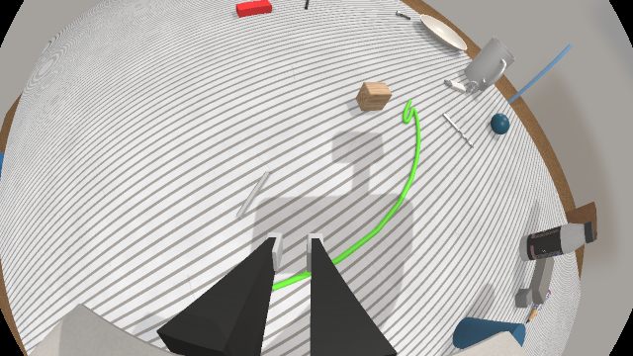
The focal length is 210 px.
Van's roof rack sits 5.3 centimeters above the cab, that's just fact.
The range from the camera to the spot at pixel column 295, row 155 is 20 centimeters.
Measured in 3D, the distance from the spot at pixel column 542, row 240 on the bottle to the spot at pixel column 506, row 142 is 21 centimeters.
